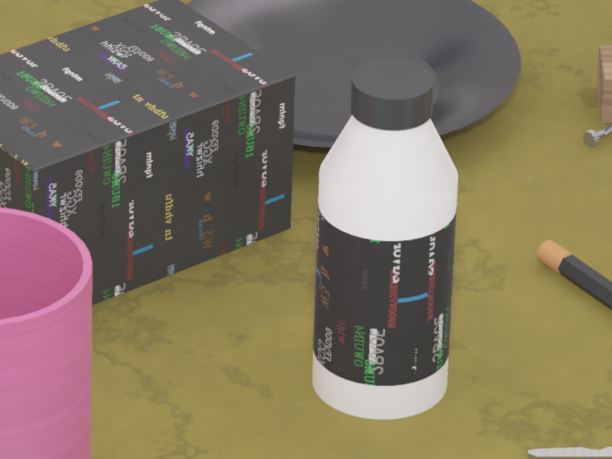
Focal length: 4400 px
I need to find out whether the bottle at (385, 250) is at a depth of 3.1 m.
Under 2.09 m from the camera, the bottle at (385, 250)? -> yes
